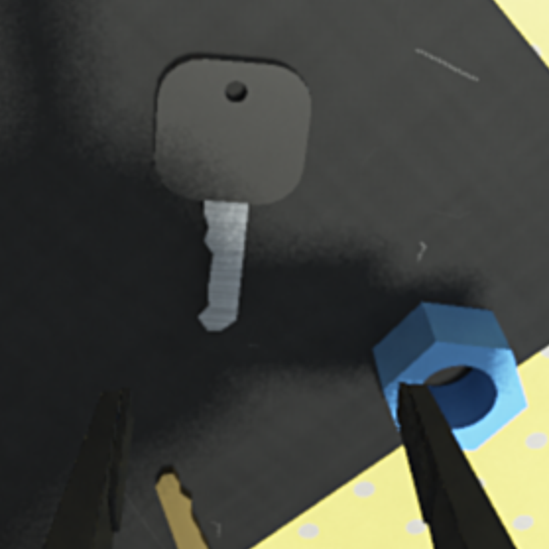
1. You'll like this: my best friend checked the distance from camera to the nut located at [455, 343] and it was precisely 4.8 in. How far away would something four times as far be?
19.2 in
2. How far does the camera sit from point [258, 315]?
5.1 in
